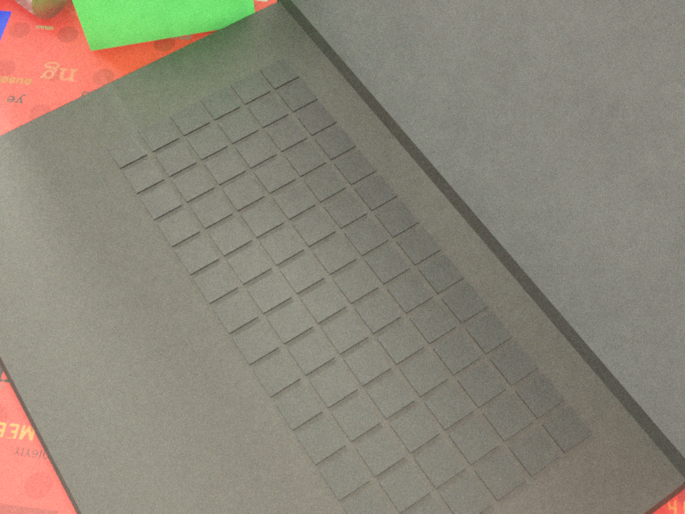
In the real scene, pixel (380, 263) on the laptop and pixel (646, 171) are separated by 0.141 m, point to point.
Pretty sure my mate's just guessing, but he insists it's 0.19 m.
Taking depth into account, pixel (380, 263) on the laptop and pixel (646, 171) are 0.141 m apart.
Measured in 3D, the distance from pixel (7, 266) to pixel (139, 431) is 0.113 m.
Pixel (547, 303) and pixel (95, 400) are 0.216 m apart.
